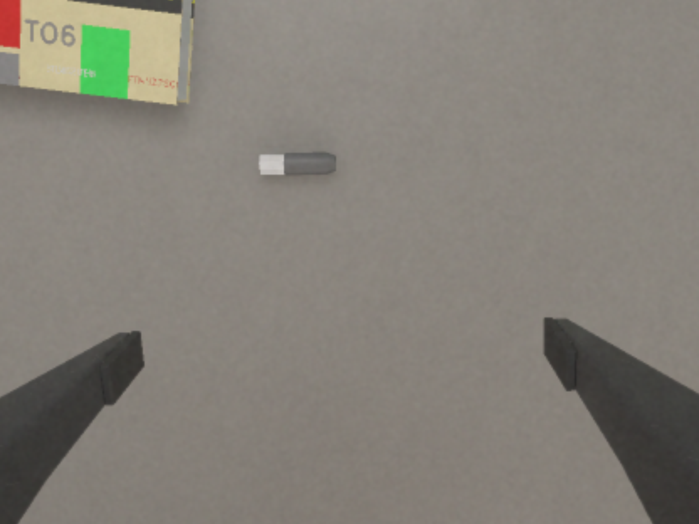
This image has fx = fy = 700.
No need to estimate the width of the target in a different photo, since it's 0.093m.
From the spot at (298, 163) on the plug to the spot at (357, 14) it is 0.095m.
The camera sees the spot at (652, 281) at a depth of 0.445m.
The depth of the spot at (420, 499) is 0.49m.
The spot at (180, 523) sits 0.5m from the camera.
